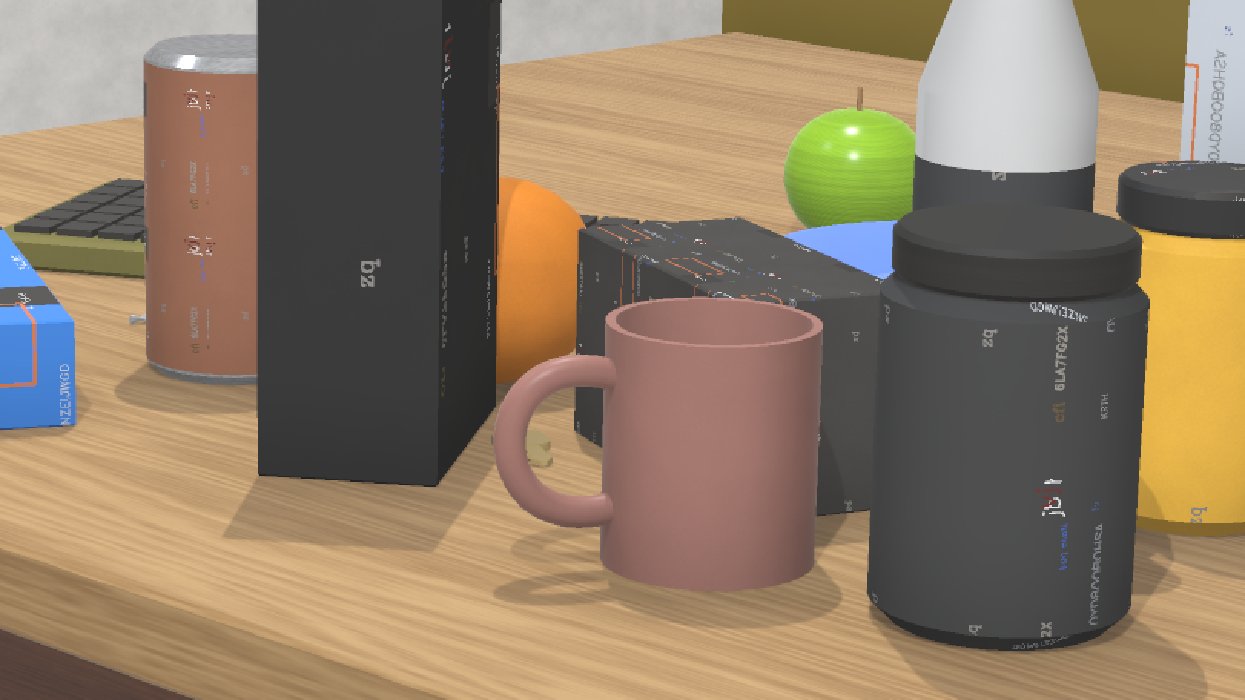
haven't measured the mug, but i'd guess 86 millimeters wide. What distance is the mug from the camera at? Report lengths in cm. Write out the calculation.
Actual size ≈ 9.9 cm
Opposite edges: (495, 436), (817, 448)
Size in pixels = √((817 − 495)² + (448 − 436)²) = 322 px
Focal length ≈ 3450 px
Distance = focal length × actual size ÷ size in pixels = 3450 × 9.9 ÷ 322 = 106.1 cm
